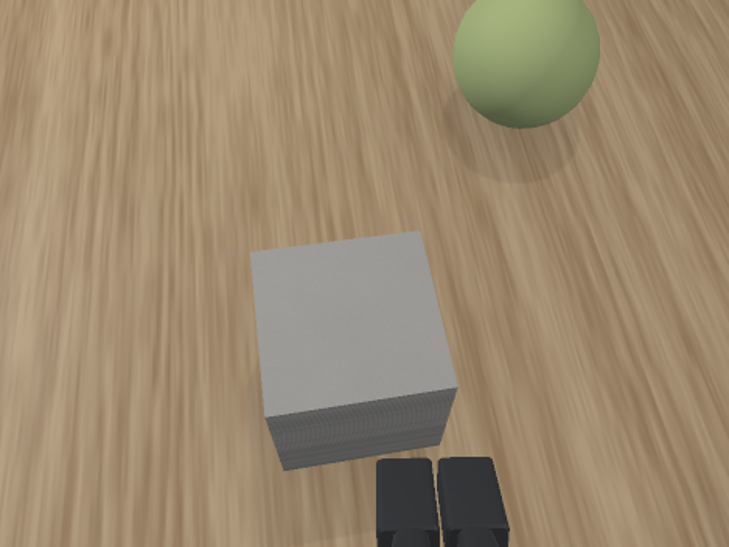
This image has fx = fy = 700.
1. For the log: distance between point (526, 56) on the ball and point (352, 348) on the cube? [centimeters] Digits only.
13
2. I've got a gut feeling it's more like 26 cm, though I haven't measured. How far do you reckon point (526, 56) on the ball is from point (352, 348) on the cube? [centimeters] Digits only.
13
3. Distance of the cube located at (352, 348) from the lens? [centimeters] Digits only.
18
